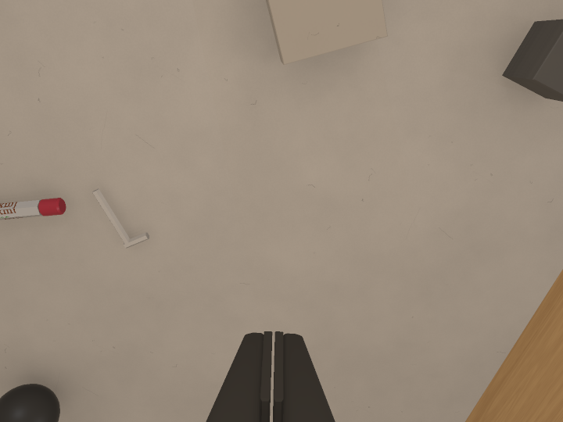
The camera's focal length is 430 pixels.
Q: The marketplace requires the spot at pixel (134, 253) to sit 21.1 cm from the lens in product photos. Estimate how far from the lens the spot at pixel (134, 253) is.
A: The camera is 27.5 cm from the spot at pixel (134, 253).
